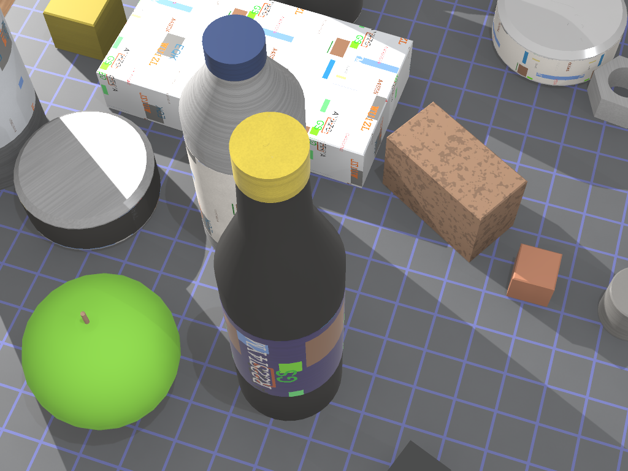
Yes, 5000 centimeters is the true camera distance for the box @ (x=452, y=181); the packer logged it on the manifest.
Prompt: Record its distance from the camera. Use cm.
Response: It looks closer to 57 centimeters, so I'd double-check that 5000 centimeters.

